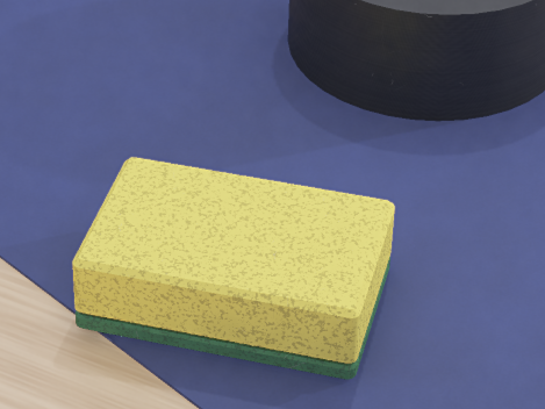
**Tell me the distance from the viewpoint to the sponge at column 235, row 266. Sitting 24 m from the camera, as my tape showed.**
24 m can't be right. It looks like about 23.6 inches.

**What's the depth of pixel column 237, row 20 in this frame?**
around 30.4 inches

